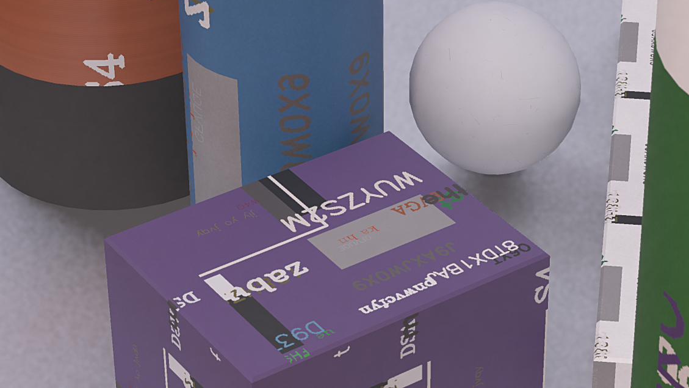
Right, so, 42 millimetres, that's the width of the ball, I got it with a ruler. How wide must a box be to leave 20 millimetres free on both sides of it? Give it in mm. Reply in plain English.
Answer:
It works out to 82 millimetres.
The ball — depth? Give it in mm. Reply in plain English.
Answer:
The depth is 562 millimetres.
